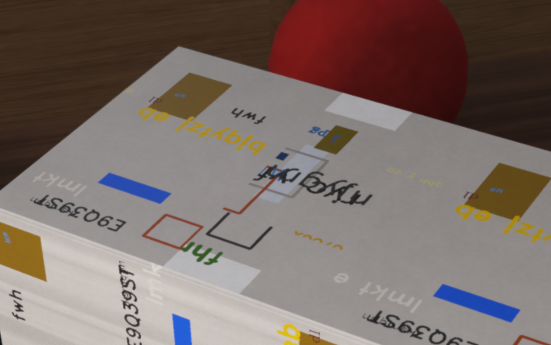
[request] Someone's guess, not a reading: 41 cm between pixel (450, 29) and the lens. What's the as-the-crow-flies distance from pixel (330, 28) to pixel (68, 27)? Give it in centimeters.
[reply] 188 cm
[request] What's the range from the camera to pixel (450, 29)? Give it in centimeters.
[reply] 52 cm
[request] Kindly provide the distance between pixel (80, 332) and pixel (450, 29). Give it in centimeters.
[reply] 29 cm
